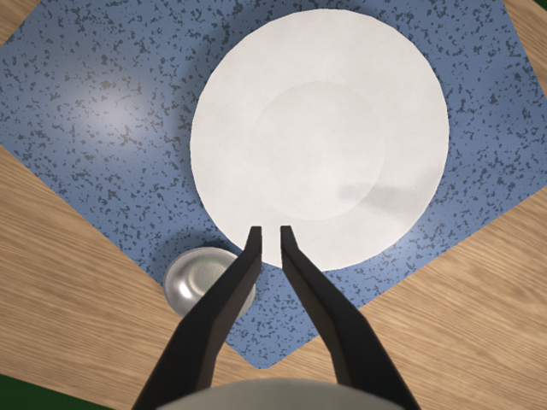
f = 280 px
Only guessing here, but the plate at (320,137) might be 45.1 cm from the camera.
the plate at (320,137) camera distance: 27.6 cm
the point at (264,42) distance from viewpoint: 23.3 cm
